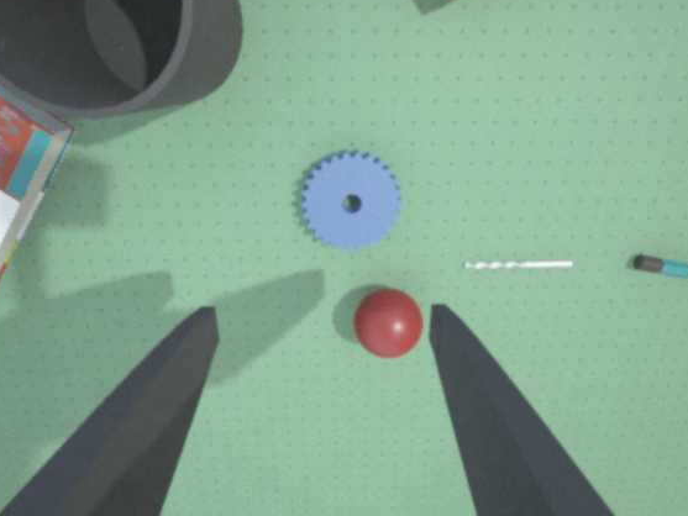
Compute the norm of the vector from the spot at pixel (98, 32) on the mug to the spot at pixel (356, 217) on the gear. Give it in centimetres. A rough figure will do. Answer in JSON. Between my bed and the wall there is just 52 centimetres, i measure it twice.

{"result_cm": 15}

